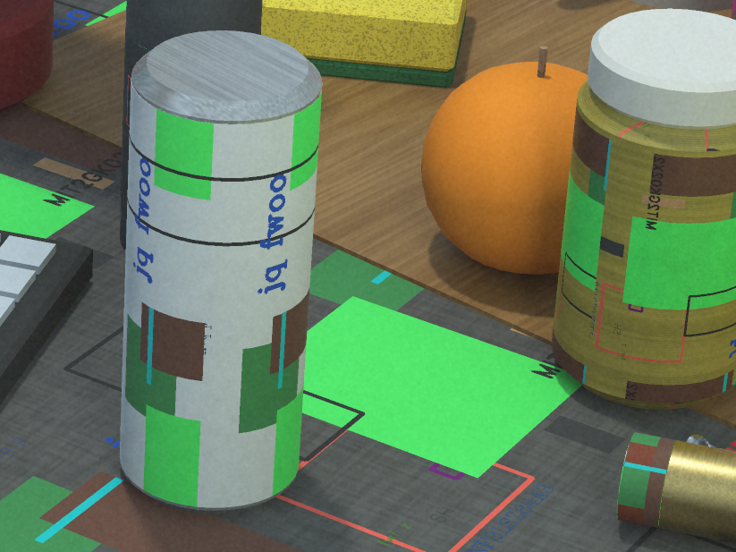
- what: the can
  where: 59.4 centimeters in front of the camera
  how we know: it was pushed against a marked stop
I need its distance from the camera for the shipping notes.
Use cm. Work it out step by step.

Distance from the camera ≈ 59.4 cm (given)
There's nothing to calculate: the depth is 59.4 cm.
